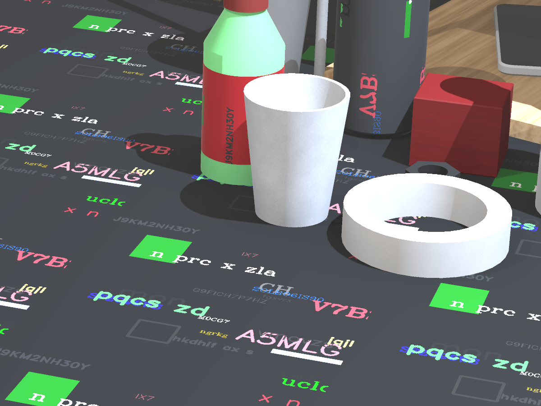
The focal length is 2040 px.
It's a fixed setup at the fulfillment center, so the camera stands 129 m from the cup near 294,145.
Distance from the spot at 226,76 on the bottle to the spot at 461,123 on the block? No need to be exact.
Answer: 17 cm
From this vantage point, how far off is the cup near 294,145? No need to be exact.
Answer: About 129 cm, going by the photo. Is 129 m a typo?
